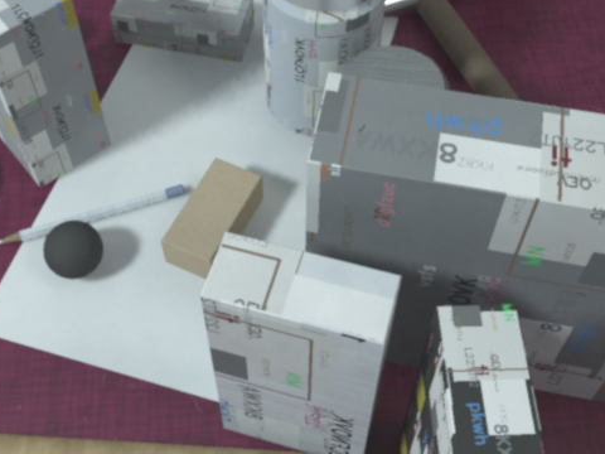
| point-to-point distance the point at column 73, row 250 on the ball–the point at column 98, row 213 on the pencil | 2.2 inches |
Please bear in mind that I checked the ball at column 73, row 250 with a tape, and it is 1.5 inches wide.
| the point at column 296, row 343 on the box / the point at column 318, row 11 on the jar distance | 9.5 inches |
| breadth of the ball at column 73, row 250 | 1.5 inches |
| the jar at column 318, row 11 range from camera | 22.9 inches |
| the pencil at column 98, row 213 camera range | 25.1 inches |
